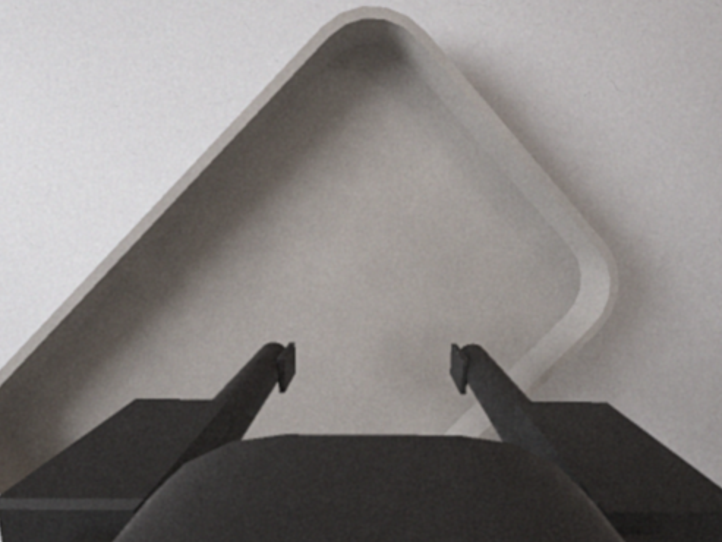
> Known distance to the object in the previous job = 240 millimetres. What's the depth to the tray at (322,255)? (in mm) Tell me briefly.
Around 182 millimetres.
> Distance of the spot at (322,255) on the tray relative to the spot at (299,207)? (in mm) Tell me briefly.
26 millimetres or so.
